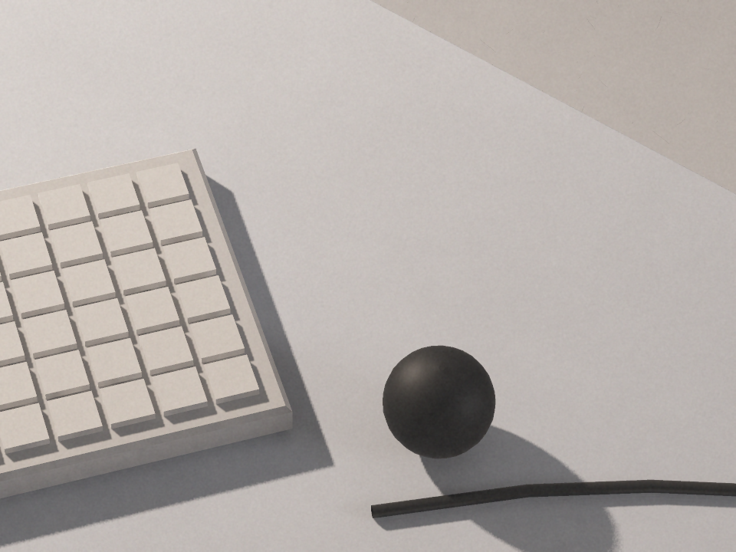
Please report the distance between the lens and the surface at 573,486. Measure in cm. 96.7cm.
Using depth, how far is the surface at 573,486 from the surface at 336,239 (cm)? 14.2cm.
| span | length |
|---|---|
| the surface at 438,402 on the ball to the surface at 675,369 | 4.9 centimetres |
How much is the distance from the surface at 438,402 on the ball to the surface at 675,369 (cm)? 4.9cm.
